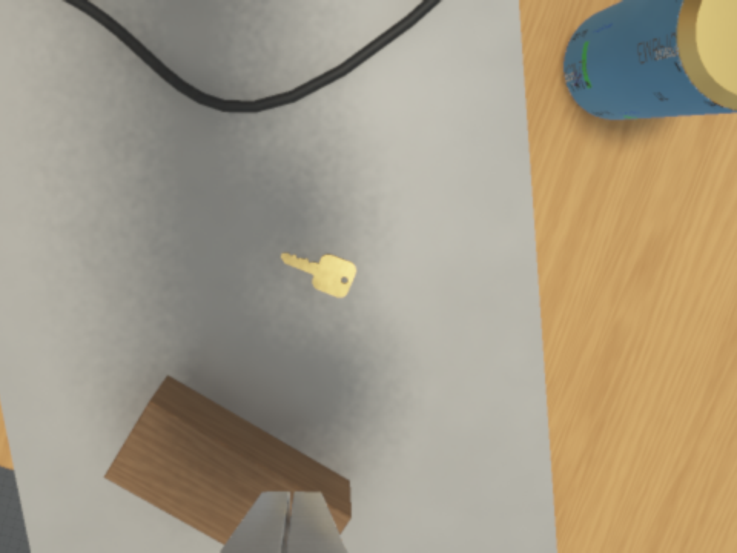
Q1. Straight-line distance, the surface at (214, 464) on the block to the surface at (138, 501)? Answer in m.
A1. 0.076 m

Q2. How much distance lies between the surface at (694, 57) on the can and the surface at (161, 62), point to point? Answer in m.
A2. 0.237 m

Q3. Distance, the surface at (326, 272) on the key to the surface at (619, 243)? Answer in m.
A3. 0.15 m

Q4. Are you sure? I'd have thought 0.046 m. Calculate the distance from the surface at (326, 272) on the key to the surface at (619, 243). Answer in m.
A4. 0.15 m

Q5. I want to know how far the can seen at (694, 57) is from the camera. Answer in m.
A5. 0.253 m

